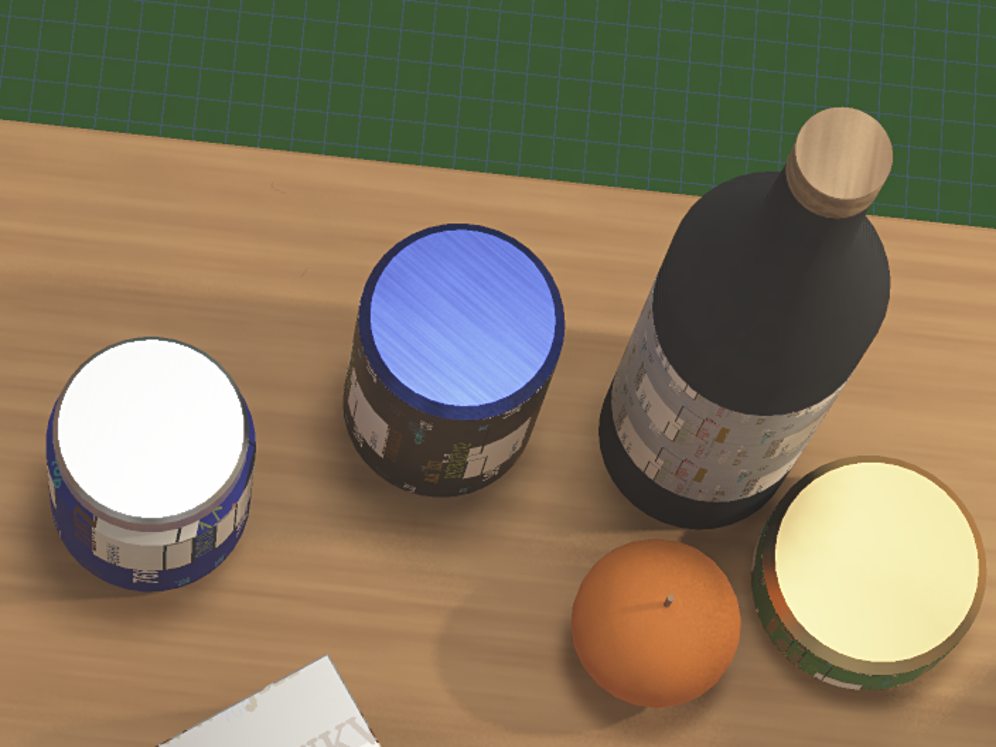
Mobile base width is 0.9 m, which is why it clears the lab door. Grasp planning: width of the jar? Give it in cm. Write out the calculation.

Distance ≈ 125.7 cm
Edges: (47, 464), (253, 464)
Size in the image = 253 − 47 = 206 px
Focal length ≈ 3510 px
Physical size = distance × size in the image ÷ focal length = 125.7 × 206 ÷ 3510 = 7.4 cm
